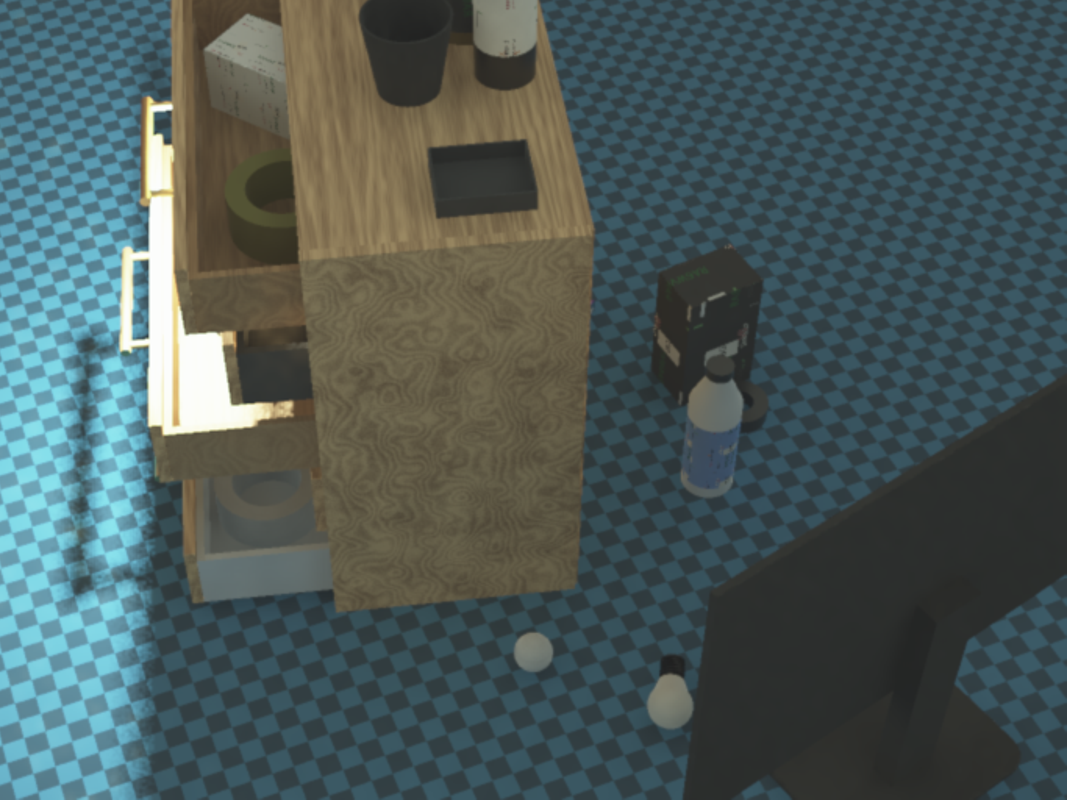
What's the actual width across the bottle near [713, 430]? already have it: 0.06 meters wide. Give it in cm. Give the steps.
Physical span = 6.0 cm (as stated)
There's nothing to calculate: the width is 6.0 cm.
